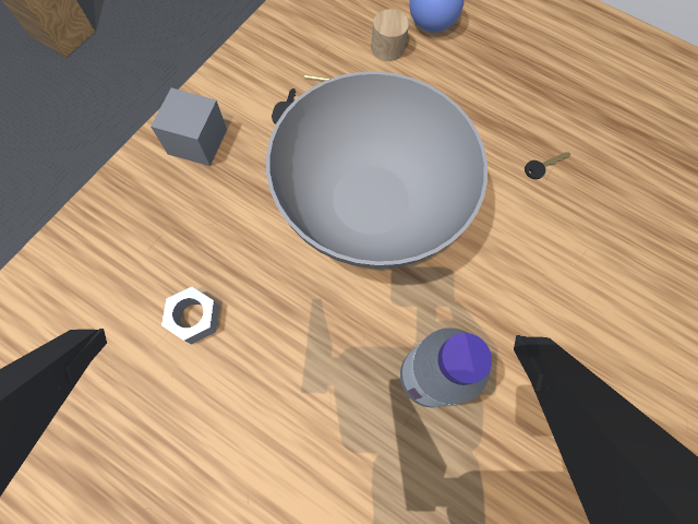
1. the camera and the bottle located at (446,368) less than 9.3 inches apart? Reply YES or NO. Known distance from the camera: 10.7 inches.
NO
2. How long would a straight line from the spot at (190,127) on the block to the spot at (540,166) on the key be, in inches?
approx. 13.1 inches
